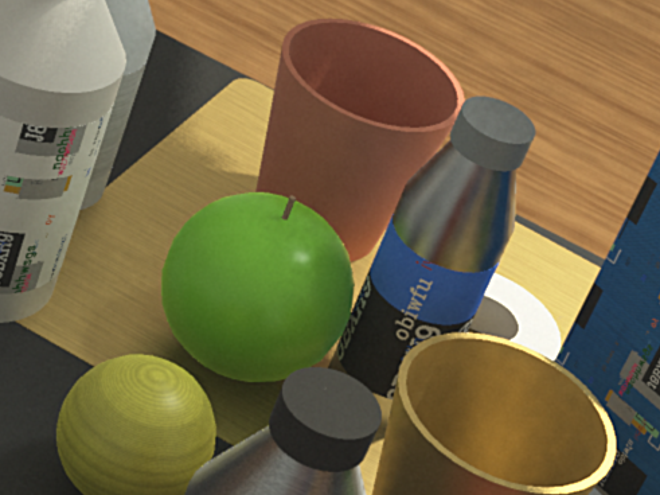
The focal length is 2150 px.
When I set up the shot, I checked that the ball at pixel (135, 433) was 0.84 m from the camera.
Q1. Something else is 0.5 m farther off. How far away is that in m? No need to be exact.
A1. That comes to 1.34 m.

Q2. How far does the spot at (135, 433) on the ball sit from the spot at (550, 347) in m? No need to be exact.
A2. The straight-line distance between the spot at (135, 433) on the ball and the spot at (550, 347) is 0.26 m.

